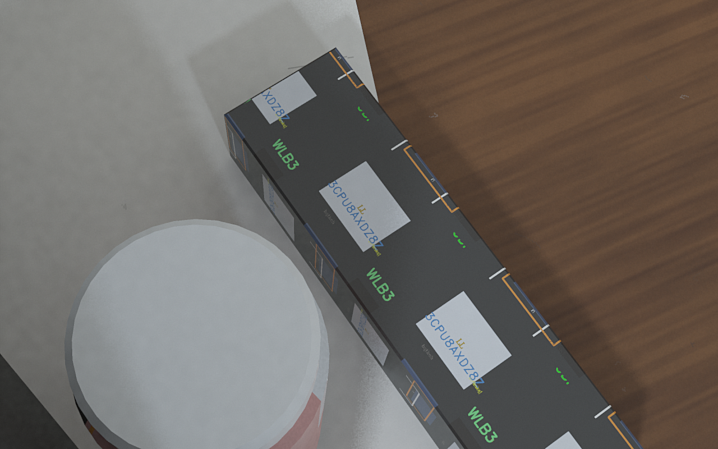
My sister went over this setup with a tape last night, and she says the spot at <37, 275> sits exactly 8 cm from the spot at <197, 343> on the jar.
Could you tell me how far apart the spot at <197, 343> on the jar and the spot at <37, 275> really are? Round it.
8 cm

